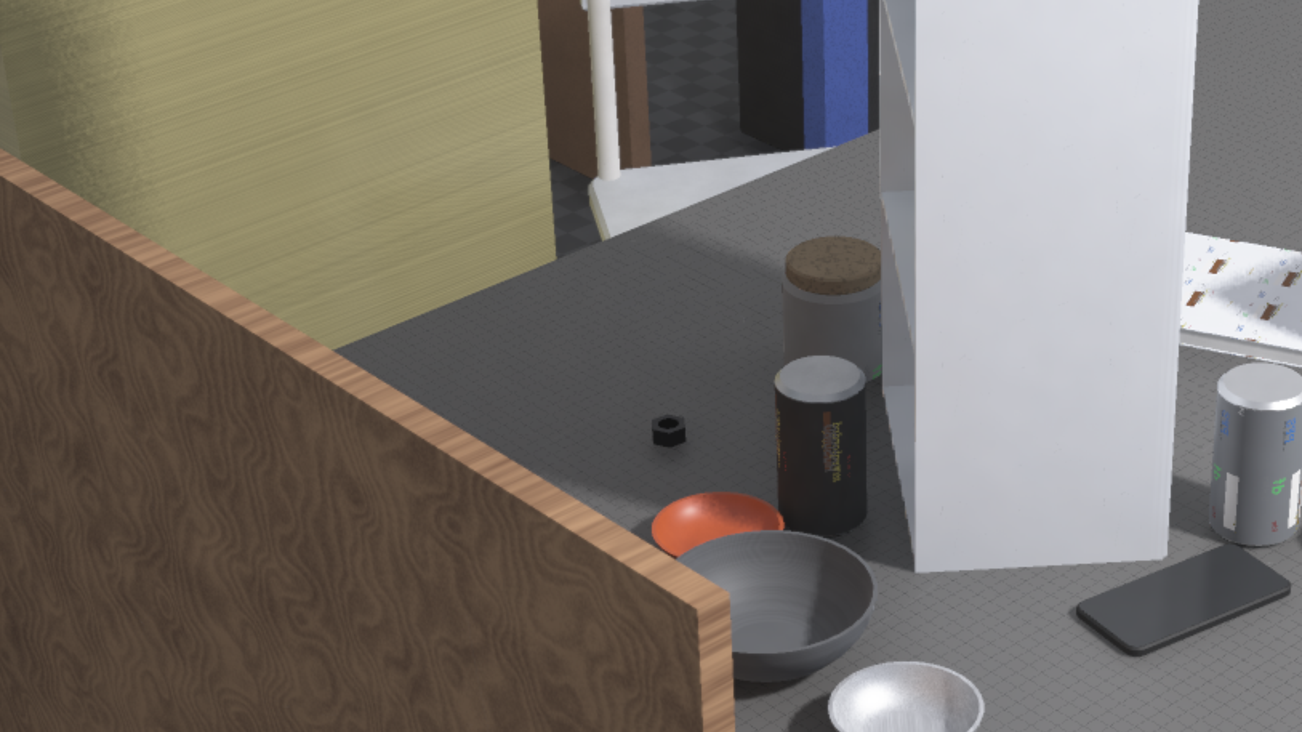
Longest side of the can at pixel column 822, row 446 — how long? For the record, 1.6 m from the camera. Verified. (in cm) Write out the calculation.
Depth = 160.0 cm, as given
Endpoints: (820, 356), (820, 535)
Size in pixels = 535 − 356 = 179 px
Focal length ≈ 2780 px
Physical size = depth × size in pixels / focal length = 160.0 × 179 / 2780 = 10.3 cm
